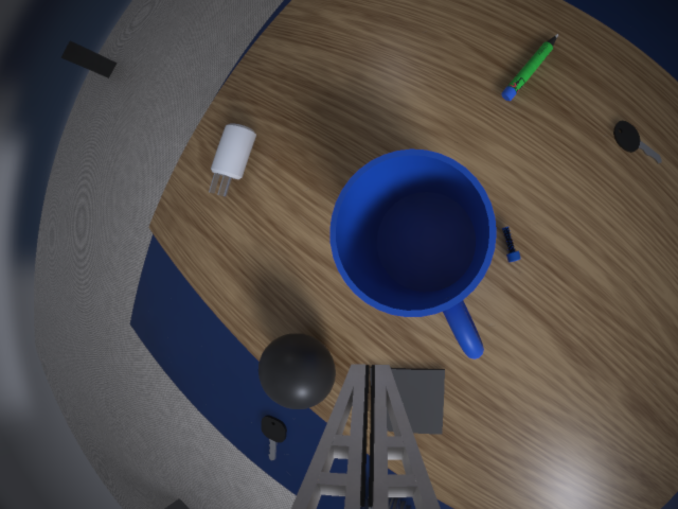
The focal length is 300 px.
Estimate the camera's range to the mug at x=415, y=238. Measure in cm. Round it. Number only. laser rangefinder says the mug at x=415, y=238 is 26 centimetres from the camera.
26
